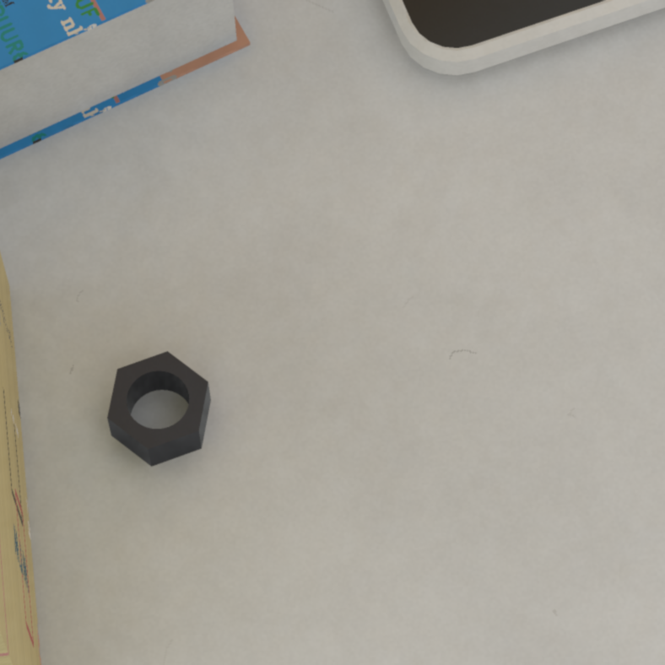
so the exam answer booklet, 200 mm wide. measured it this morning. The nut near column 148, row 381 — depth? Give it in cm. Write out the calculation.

Physical span ≈ 1.8 cm
Endpoints: (109, 426), (208, 391)
Apparent span = √((208 - 109)² + (426 - 391)²) = 105 px
Focal length ≈ 3060 px
Depth = focal length × physical span / apparent span = 3060 × 1.8 / 105 = 52.5 cm
